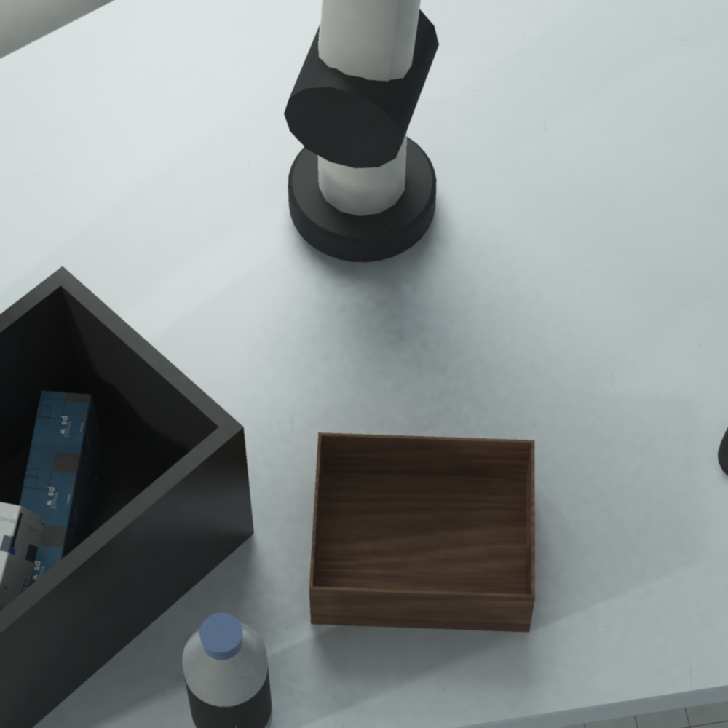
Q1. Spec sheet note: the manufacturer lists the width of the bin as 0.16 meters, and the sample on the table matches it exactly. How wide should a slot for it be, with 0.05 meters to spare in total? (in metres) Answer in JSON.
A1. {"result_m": 0.21}

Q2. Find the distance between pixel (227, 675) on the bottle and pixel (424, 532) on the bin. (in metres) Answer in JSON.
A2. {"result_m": 0.23}

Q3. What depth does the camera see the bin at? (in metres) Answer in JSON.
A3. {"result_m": 1.52}

